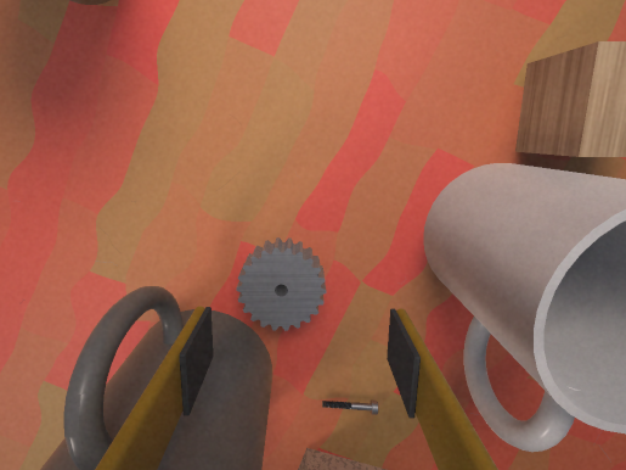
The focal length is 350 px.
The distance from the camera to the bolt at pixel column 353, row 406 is 214 mm.
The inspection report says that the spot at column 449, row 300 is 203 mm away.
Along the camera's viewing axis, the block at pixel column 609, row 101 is 135 mm out.
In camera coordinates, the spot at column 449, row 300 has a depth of 203 mm.
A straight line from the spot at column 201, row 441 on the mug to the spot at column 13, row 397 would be 166 mm long.
